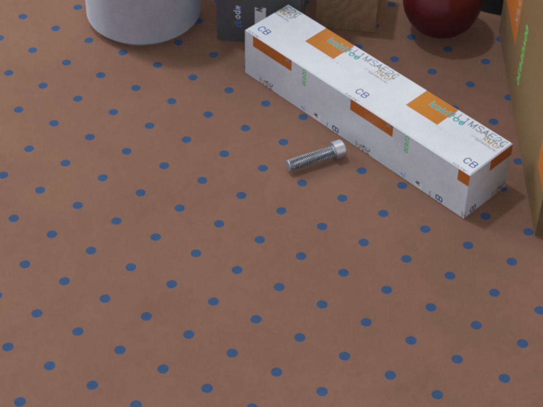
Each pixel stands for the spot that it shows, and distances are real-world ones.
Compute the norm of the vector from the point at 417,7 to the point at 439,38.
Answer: 1.2 in
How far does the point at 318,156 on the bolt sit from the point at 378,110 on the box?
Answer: 1.9 in
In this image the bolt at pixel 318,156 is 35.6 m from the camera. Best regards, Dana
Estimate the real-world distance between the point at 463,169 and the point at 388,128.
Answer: 2.4 in
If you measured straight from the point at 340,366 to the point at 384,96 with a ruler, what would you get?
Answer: 7.8 in
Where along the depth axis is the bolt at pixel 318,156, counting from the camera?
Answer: 35.6 m can't be right. It looks like about 35.6 in.
